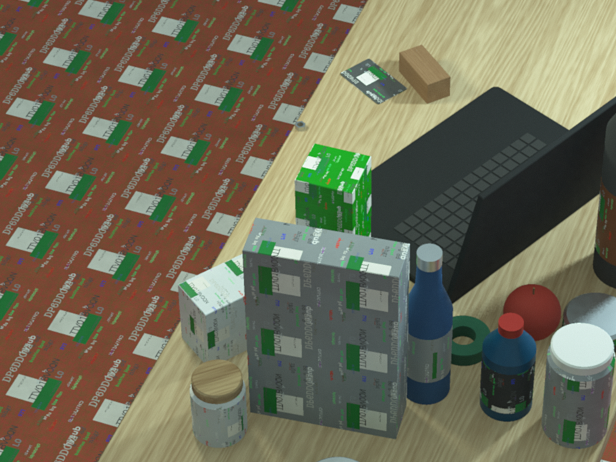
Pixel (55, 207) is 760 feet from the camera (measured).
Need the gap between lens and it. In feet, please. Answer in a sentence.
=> About 13.1 feet, going by the photo. Is 760 feet a typo?
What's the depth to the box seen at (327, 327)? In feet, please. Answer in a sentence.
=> That's 8.7 feet.
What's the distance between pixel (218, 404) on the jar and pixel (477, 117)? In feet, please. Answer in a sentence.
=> The distance is about 2.2 feet.
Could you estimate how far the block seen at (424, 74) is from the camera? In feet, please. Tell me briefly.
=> Looks like 10.5 feet.
